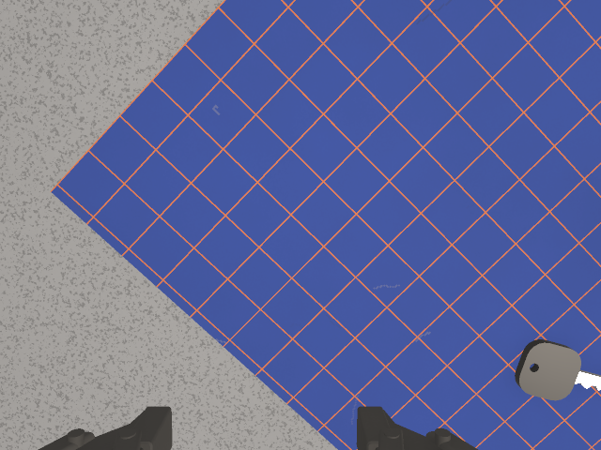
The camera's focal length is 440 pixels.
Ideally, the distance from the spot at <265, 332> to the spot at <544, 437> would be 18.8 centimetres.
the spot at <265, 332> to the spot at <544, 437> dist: 13.5 centimetres
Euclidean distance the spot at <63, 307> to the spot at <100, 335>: 1.9 centimetres
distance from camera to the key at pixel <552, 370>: 19.1 centimetres
